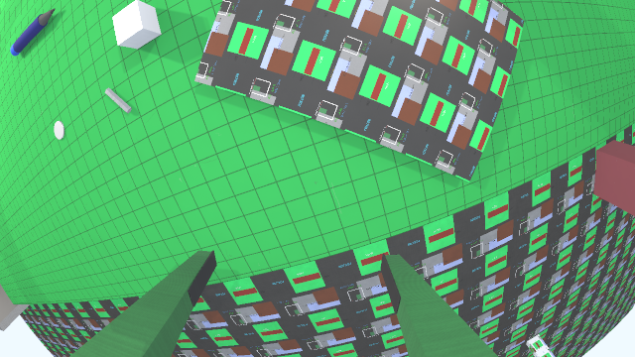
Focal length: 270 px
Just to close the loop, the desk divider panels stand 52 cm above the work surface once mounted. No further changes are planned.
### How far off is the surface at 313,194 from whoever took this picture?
The depth of the surface at 313,194 is 22 cm.

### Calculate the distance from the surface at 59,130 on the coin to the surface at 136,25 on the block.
The direct distance between the surface at 59,130 on the coin and the surface at 136,25 on the block works out to 17 cm.

